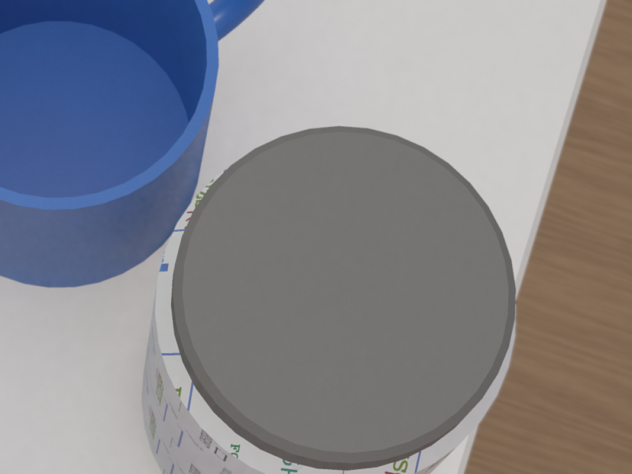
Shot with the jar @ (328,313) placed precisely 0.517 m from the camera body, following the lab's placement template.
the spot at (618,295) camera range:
1.446 m.
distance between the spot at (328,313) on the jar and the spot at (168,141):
0.163 m.
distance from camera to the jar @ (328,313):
0.517 m.
